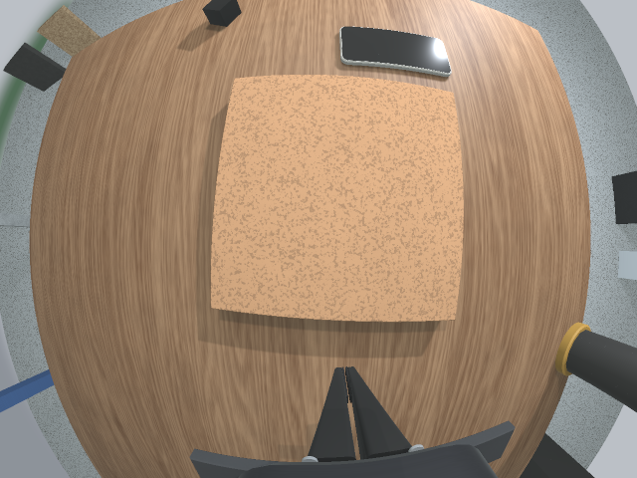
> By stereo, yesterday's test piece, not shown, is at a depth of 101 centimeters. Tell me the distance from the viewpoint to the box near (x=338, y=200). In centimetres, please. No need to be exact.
approx. 22 centimeters
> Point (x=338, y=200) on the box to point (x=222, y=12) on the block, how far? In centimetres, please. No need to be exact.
approx. 31 centimeters
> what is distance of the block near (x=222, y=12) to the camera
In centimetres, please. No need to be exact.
approx. 23 centimeters
